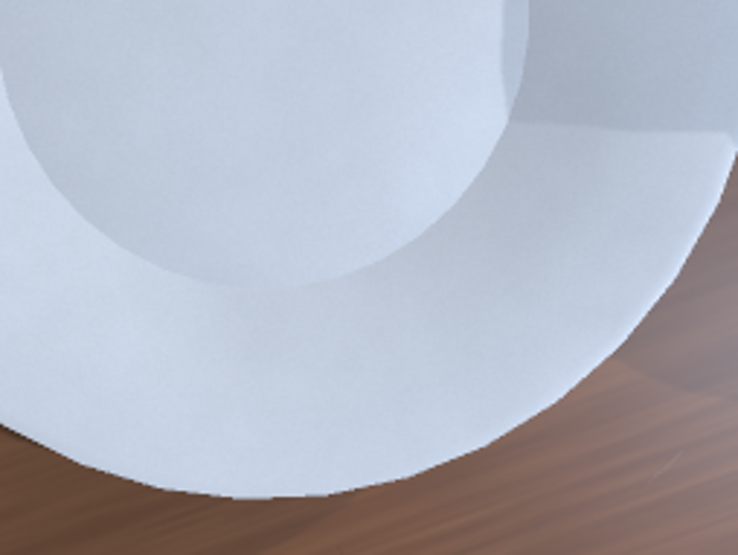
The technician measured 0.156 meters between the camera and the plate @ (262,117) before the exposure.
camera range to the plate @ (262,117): 0.156 meters.
